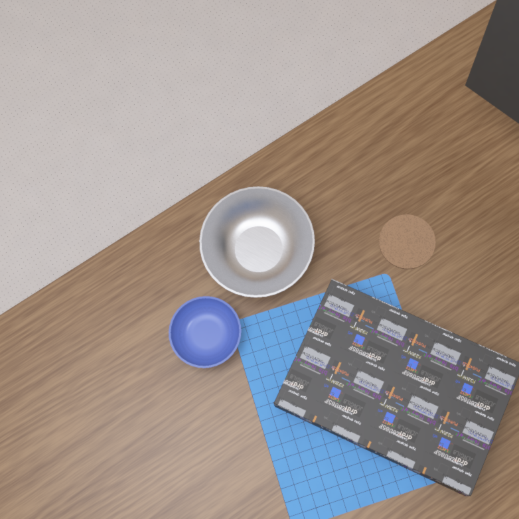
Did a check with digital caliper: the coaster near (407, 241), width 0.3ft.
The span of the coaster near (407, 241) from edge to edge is 0.3ft.
